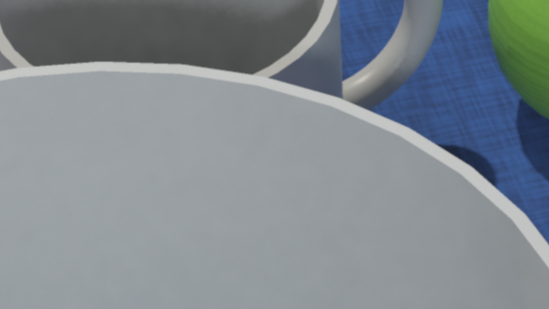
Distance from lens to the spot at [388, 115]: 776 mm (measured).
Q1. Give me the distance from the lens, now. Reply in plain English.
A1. The range from the camera to the spot at [388, 115] is 776 mm.

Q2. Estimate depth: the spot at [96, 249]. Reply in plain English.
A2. The z-distance from the camera to the spot at [96, 249] is 645 mm.

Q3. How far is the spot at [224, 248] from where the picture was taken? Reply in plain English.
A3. Relative to the camera, the spot at [224, 248] sits at a depth of 640 mm.

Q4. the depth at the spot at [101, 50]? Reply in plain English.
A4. The camera sees the spot at [101, 50] at a depth of 753 mm.

